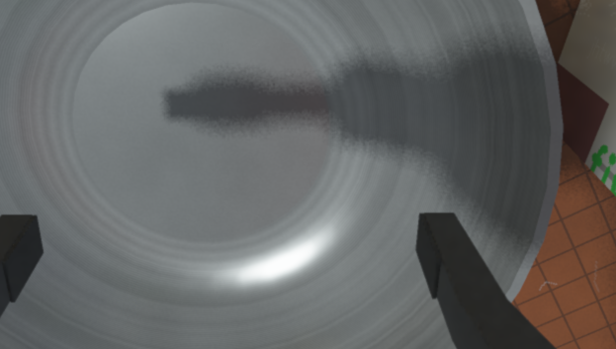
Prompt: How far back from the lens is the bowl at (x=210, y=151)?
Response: 210 millimeters

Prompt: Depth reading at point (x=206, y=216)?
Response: 220 millimeters

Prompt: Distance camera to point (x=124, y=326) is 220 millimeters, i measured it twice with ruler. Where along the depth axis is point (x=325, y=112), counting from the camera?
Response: 203 millimeters

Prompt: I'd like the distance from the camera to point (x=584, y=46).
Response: 188 millimeters

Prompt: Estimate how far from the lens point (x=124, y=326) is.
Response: 220 millimeters

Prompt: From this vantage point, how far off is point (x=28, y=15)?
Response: 181 millimeters

